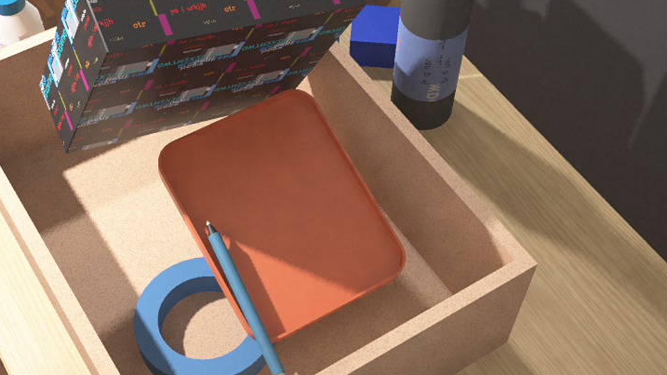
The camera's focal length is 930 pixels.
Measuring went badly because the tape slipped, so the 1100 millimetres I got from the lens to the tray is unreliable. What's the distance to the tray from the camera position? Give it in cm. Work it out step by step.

Physical size ≈ 14.5 cm
Edges: (202, 254), (356, 169)
Apparent size = √((356 - 202)² + (254 - 169)²) = 176 px
Distance = focal length × physical size / apparent size = 930 × 14.5 / 176 = 76.6 cm
